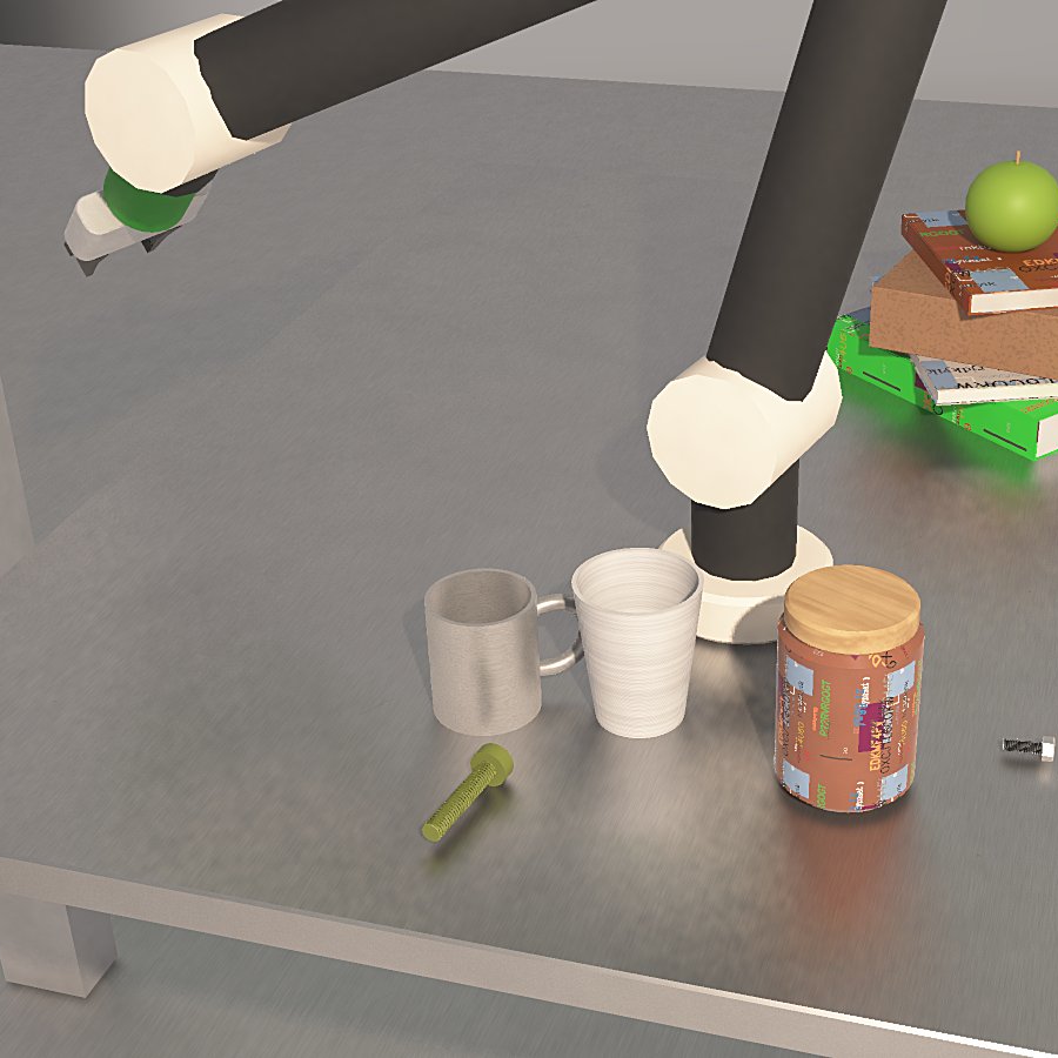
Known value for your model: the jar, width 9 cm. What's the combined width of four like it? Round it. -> 36 cm
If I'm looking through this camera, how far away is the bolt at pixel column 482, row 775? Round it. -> 120 cm
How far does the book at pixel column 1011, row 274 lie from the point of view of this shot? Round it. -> 164 cm
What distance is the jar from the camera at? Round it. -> 113 cm
